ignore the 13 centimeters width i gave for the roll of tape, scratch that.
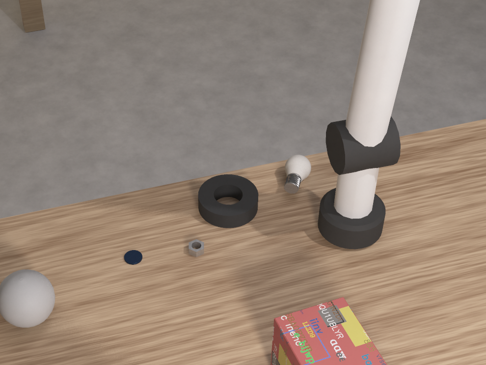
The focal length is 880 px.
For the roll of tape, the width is 6.5 centimeters.
